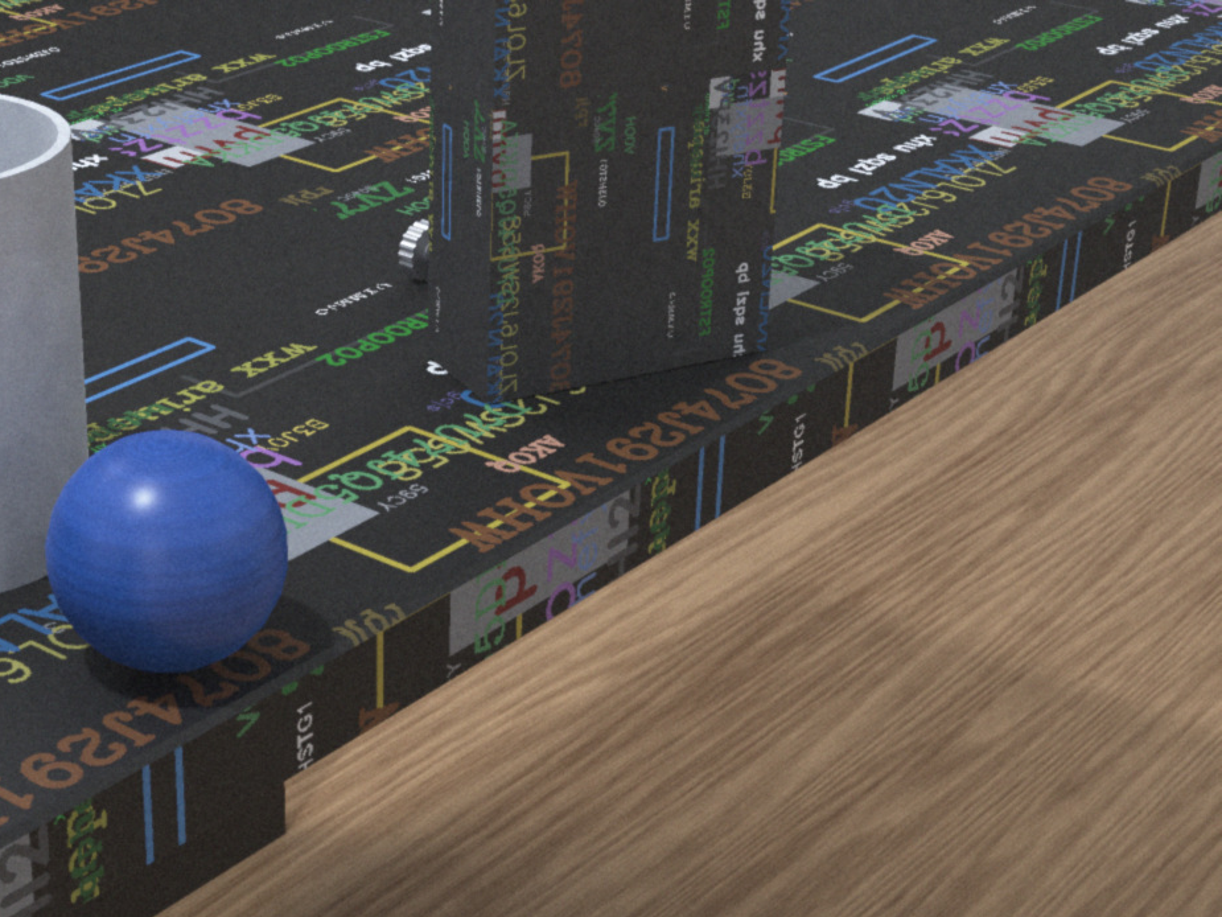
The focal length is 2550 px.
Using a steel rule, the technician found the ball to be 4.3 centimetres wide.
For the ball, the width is 4.3 centimetres.
